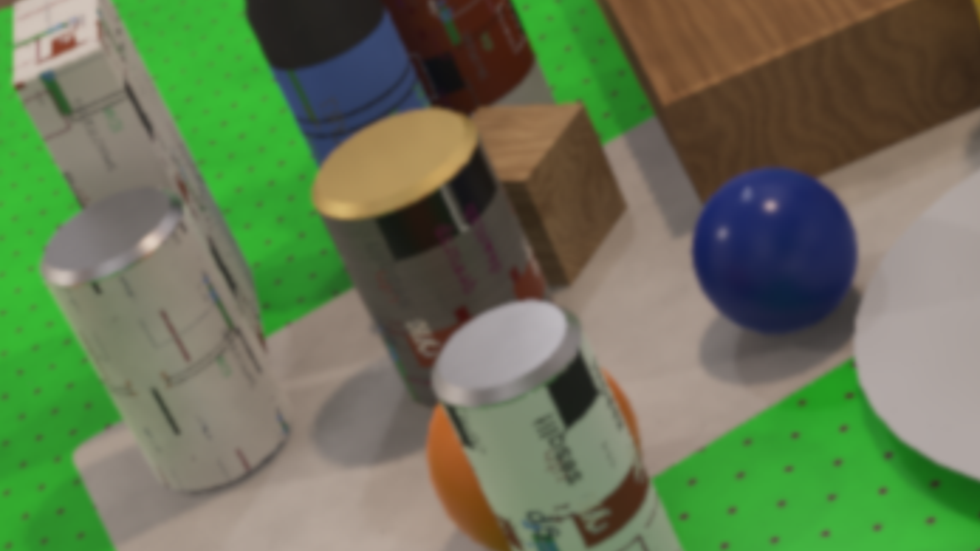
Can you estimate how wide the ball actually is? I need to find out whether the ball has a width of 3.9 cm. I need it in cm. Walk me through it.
Depth ≈ 92.9 cm
Opposite edges: (693, 252), (857, 252)
Span in pixels = 857 - 693 = 164 px
Focal length ≈ 2360 px
Physical span = depth × span in pixels / focal length = 92.9 × 164 / 2360 = 6.5 cm
